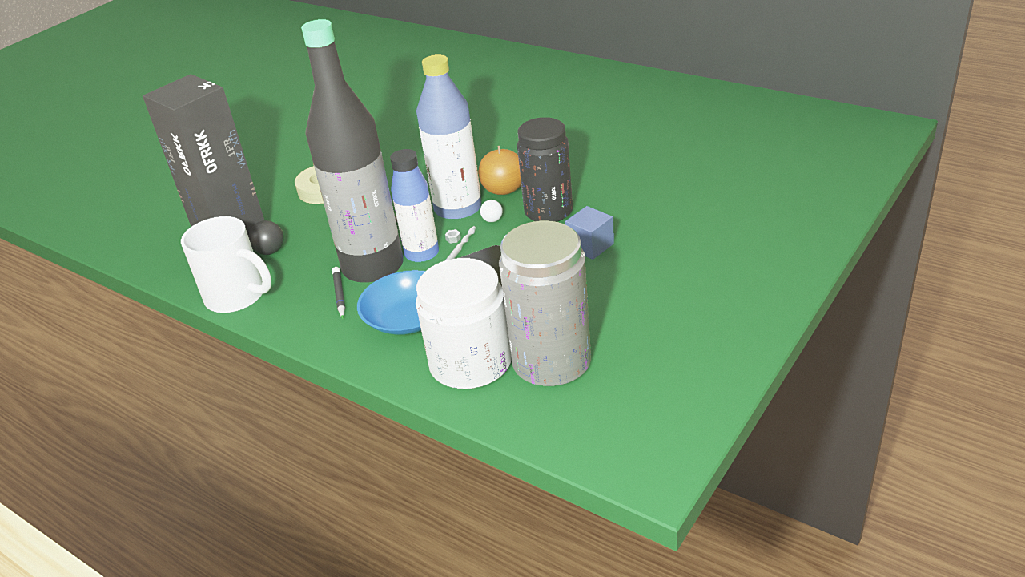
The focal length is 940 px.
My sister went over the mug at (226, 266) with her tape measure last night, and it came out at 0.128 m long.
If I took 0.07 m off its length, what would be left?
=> 0.058 m
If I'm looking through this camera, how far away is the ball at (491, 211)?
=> 1.335 m
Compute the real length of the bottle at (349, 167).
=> 0.349 m
